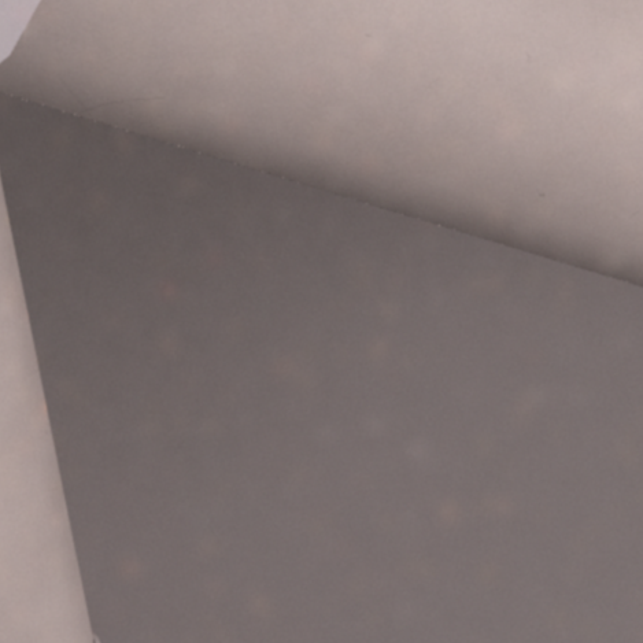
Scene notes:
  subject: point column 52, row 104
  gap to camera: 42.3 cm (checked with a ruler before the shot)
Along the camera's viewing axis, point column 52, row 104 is 42.3 cm out.
